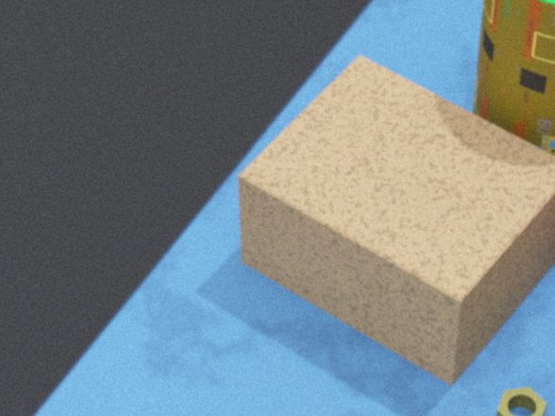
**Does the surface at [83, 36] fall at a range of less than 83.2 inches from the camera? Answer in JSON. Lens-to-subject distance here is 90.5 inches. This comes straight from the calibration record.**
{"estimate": false}

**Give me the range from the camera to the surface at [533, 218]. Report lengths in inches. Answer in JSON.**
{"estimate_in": 33.4}

